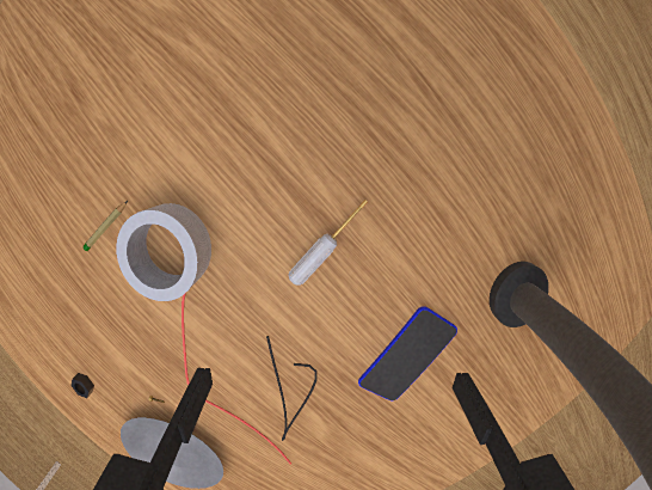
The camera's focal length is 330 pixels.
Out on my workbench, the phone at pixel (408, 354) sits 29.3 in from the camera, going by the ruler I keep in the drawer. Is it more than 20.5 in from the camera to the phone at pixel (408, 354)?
Yep.
